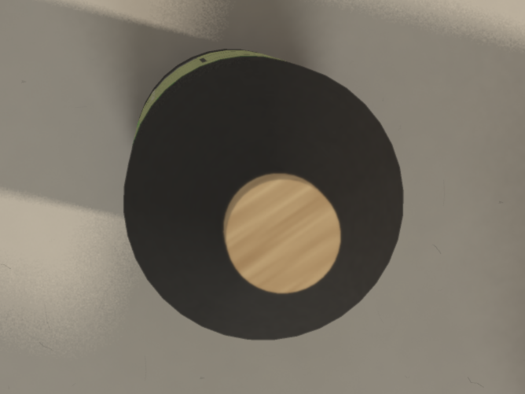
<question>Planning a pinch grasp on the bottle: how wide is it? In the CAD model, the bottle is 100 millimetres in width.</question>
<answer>100 millimetres</answer>
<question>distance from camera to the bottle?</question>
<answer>464 millimetres</answer>
